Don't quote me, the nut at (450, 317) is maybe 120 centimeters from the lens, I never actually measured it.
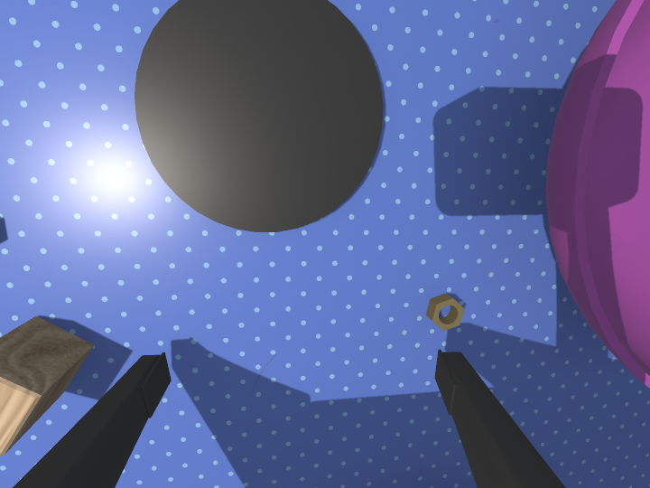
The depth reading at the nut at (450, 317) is 15.6 centimeters.
